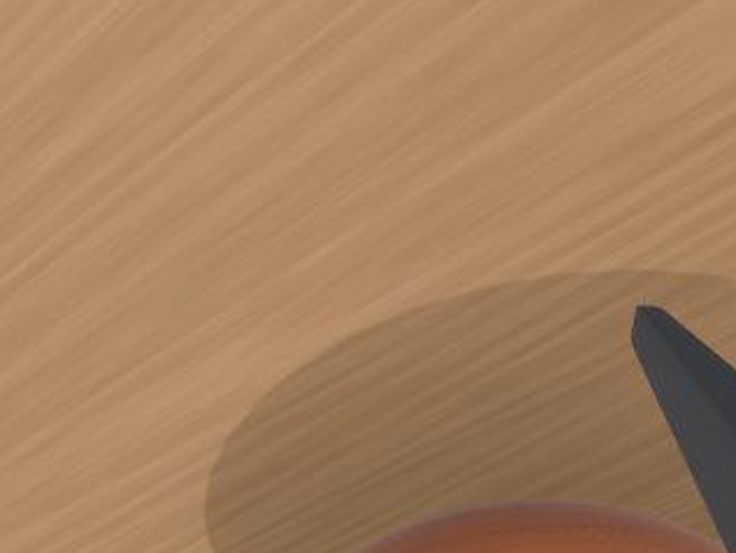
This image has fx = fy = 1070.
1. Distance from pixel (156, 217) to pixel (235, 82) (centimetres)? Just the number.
3
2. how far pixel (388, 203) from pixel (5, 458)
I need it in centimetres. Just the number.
11
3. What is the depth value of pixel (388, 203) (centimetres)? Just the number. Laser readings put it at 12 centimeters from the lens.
12
